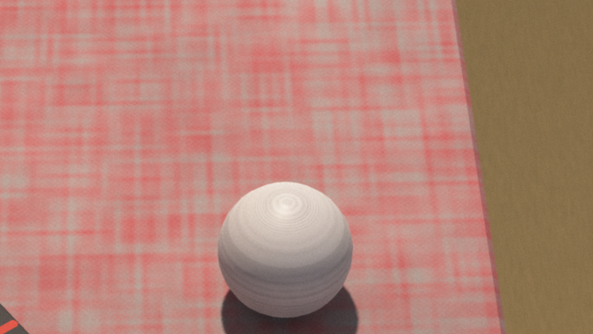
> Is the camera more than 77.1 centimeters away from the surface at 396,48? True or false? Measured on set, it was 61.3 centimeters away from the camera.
False
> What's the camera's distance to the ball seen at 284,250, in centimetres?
52.4
